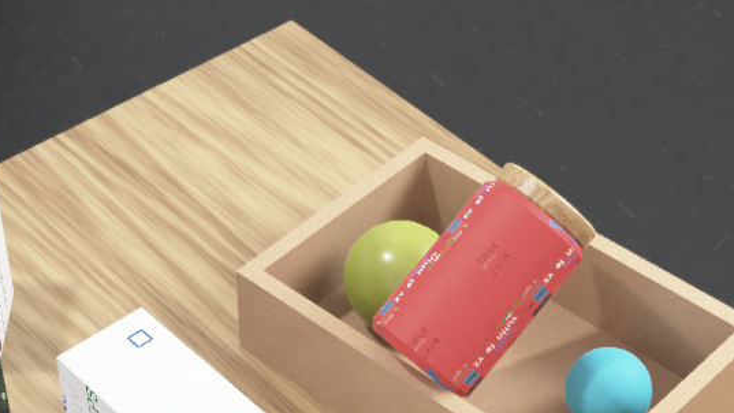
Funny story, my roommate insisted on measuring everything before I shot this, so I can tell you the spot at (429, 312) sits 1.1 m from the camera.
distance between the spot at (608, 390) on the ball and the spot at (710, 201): 1.226 m
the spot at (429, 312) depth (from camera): 1.1 m
